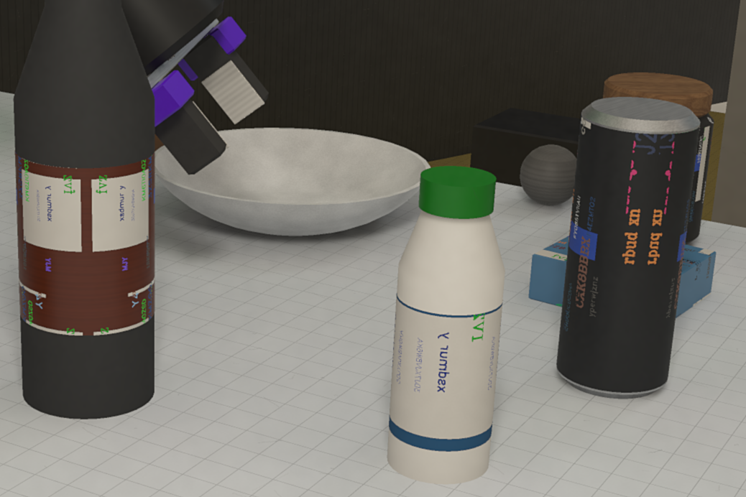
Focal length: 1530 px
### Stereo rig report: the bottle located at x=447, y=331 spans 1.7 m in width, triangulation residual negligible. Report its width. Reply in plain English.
1.7 m can't be right. It looks like about 1.7 inches.

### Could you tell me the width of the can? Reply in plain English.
It's about 2 inches across.

